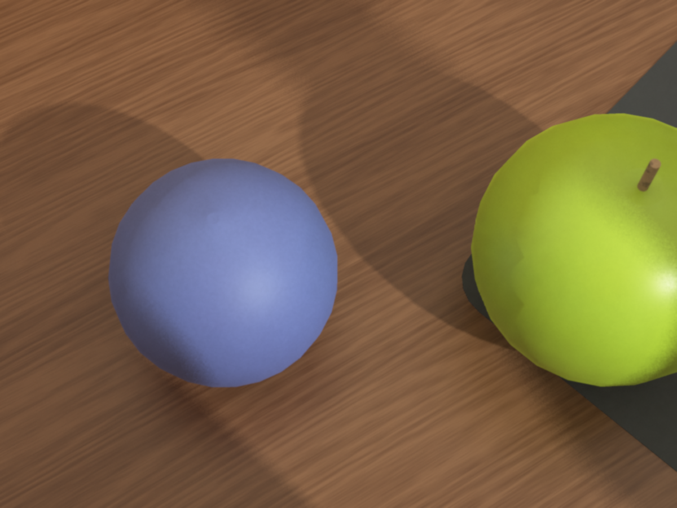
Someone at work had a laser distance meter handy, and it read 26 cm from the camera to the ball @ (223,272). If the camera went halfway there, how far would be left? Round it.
13 cm.
